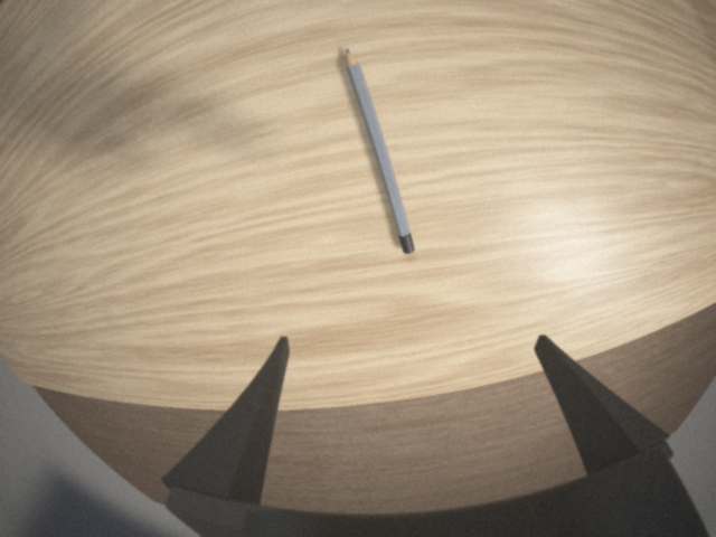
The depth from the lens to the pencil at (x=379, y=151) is 19 cm.
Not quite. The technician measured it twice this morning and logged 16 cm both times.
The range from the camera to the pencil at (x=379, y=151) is 16 cm.
